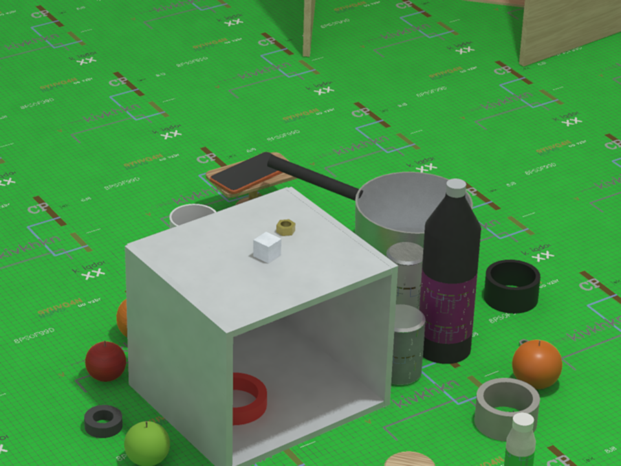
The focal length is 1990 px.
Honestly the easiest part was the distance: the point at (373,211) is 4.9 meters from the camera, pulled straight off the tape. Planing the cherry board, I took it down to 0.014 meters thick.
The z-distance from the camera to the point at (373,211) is 4.9 meters.
